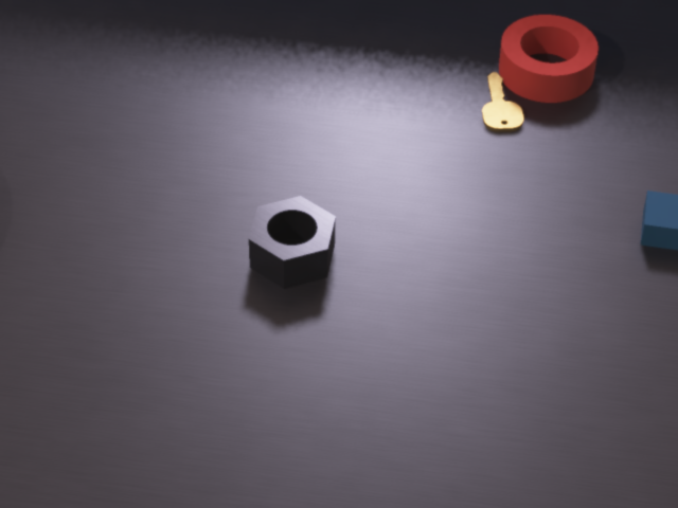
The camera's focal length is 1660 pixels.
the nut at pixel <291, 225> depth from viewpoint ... 81 cm.
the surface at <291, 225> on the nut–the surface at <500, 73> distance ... 17 cm.
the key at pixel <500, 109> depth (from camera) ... 89 cm.
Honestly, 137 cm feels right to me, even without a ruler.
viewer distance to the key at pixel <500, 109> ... 89 cm.
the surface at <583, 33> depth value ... 91 cm.
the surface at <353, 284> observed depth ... 80 cm.
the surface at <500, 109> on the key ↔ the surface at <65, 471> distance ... 31 cm.
